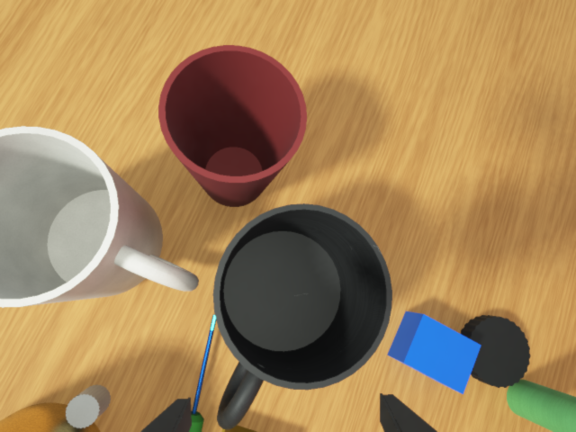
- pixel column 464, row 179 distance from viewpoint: 30.4 centimetres.
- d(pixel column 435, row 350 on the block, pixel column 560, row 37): 31.4 centimetres.
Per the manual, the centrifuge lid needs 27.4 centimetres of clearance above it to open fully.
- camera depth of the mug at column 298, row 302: 26.3 centimetres.
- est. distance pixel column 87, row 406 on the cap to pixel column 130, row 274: 8.4 centimetres.
